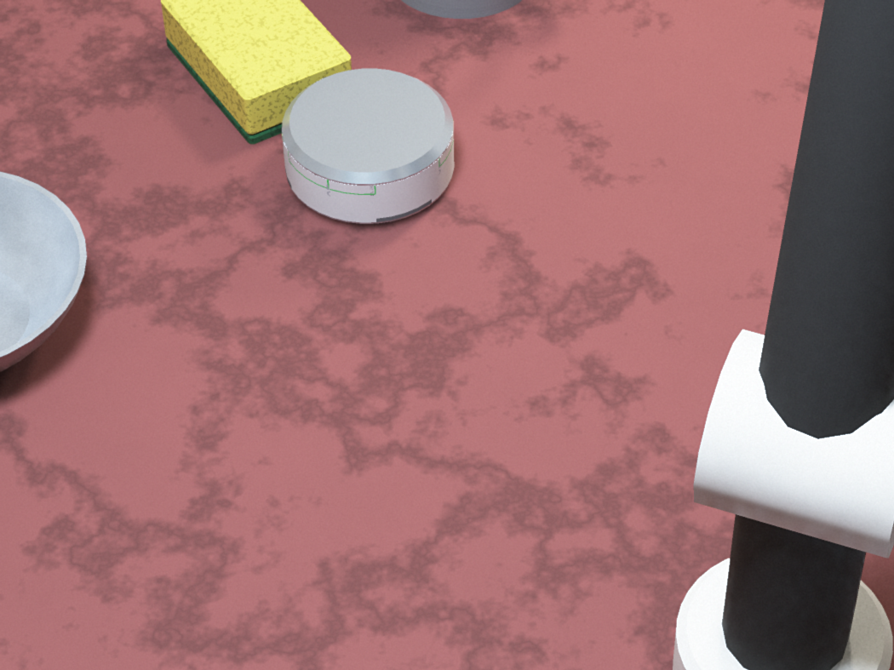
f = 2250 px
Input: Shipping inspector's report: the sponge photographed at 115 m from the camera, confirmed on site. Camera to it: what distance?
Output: About 115 cm, going by the photo. Is 115 m a typo?
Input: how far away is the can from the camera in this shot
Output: approx. 110 cm
